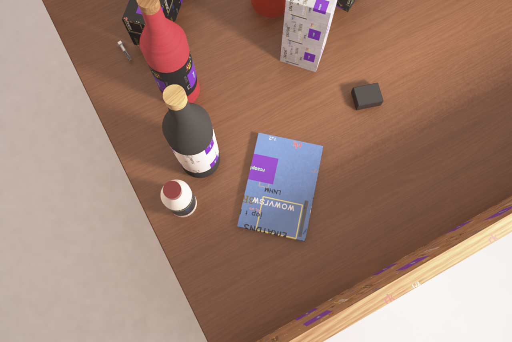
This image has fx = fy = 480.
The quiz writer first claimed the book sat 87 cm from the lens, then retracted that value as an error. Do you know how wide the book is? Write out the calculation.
Depth ~ 89.4 cm
Endpoints: (247, 180), (313, 193)
Apparent span = sqrt((313 - 247)**2 + (193 - 180)**2) = 67 px
Real span = depth * apparent span / focal length = 89.4 * 67 / 480 = 12.5 cm
